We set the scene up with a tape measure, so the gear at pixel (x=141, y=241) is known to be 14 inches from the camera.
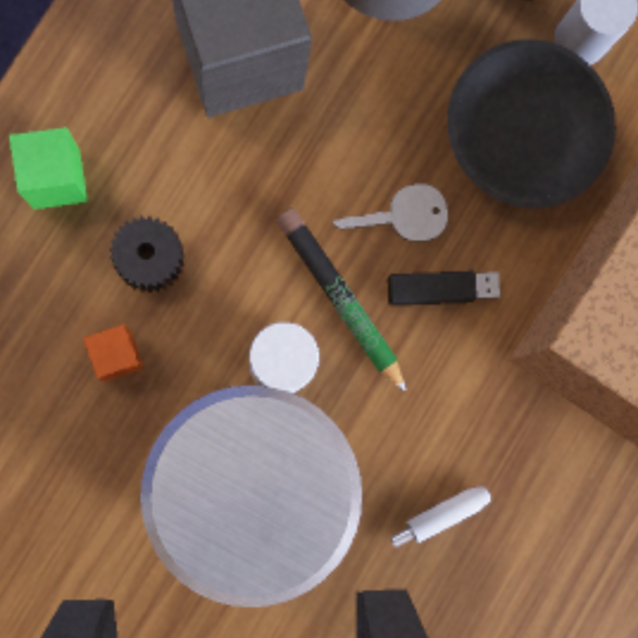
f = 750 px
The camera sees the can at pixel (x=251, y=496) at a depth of 9.7 inches.
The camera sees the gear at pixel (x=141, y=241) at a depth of 14 inches.
